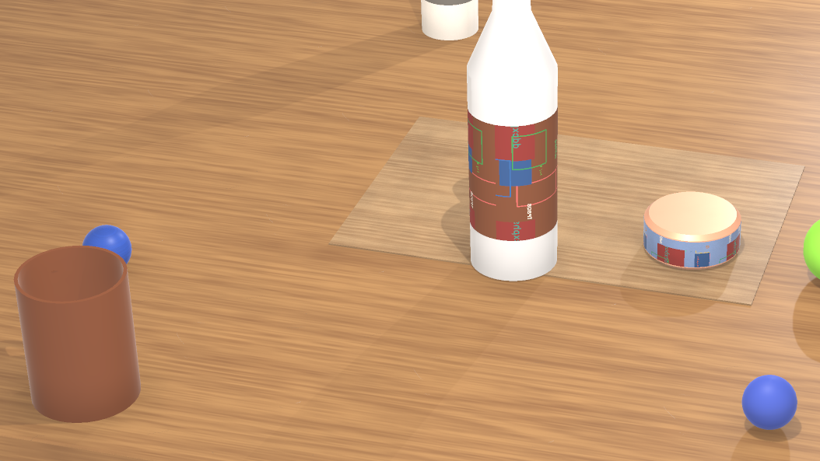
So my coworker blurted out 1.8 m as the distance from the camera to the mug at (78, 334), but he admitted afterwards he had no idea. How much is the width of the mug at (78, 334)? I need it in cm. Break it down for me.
Distance ≈ 175.3 cm
Edges: (23, 341), (133, 327)
Apparent span = sqrt((133 - 23)^2 + (341 - 327)^2) = 111 px
Focal length ≈ 2250 px
Real span = distance * apparent span / focal length = 175.3 * 111 / 2250 = 8.6 cm
